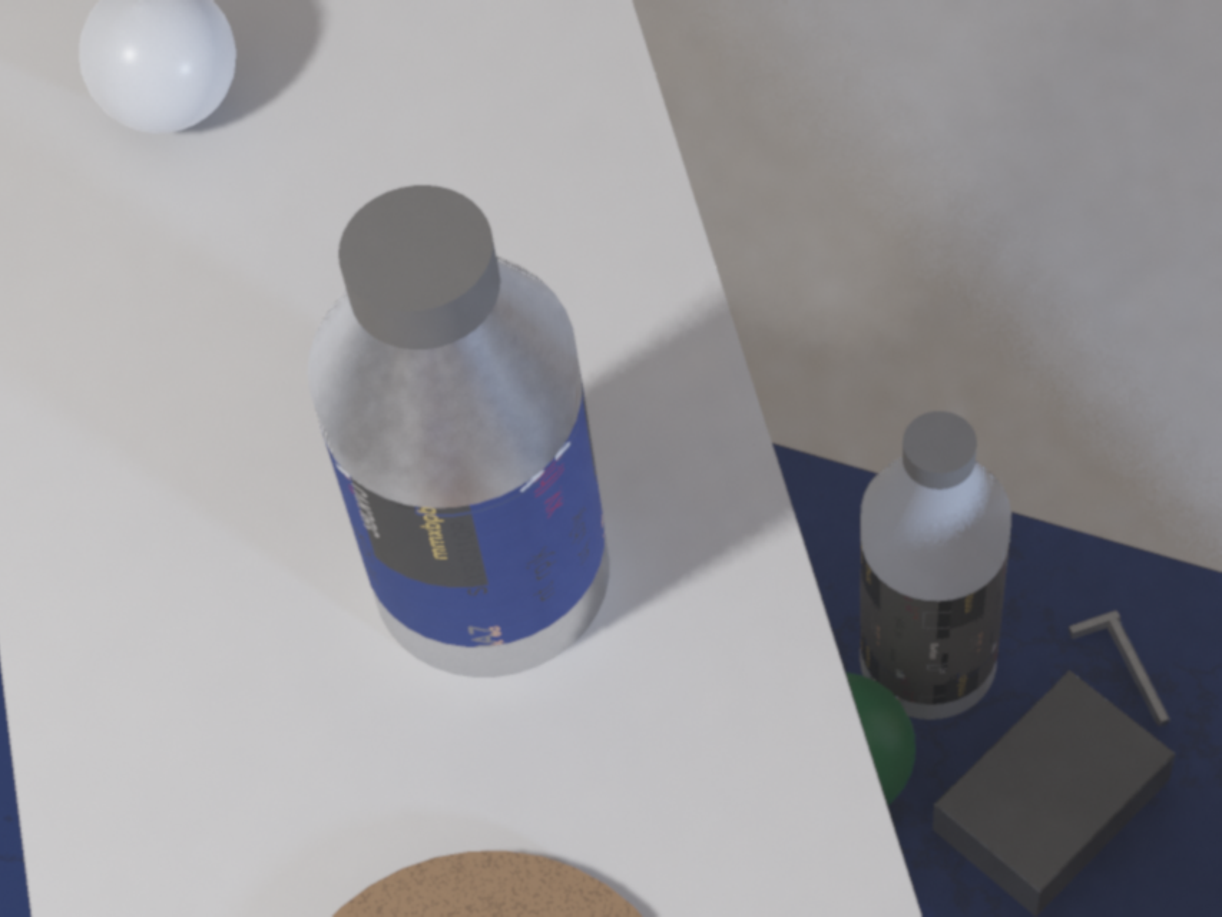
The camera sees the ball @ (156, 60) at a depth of 66.8 centimeters.
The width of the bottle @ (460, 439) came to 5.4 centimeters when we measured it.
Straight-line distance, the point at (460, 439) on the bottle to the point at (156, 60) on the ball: 18.8 centimeters.
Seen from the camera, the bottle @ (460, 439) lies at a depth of 52.8 centimeters.
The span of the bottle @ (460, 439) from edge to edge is 5.4 centimeters.
